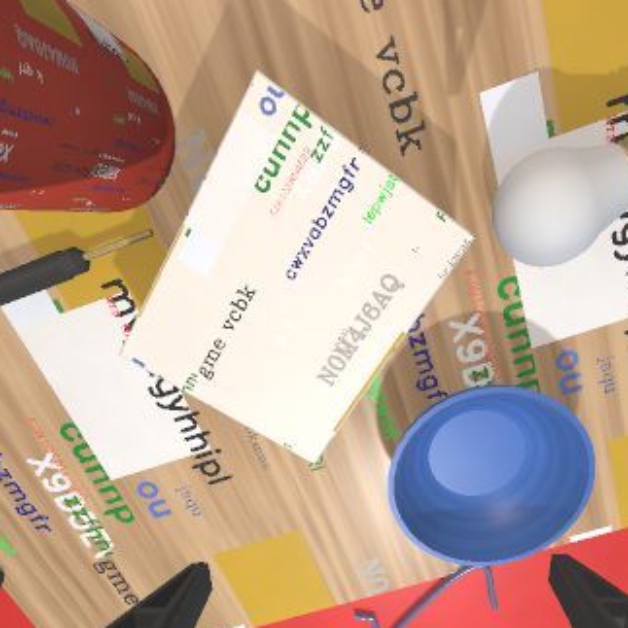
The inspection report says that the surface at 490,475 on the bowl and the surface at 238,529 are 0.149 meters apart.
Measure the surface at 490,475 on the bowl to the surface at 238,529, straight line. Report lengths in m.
0.149 meters
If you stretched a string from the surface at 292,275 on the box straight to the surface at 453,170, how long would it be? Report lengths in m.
0.088 meters
